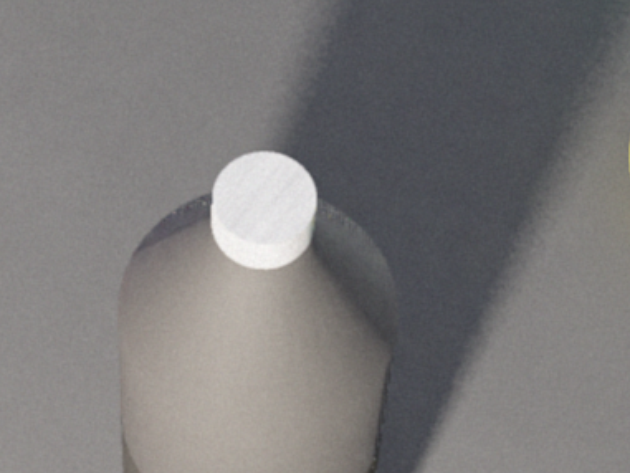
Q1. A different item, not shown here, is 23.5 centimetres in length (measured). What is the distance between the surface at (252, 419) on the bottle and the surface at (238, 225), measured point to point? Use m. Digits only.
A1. 0.077

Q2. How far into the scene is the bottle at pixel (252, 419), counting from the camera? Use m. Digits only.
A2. 0.981

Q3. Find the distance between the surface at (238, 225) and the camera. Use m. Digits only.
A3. 0.931

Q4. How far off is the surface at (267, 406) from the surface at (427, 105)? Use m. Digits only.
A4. 0.348

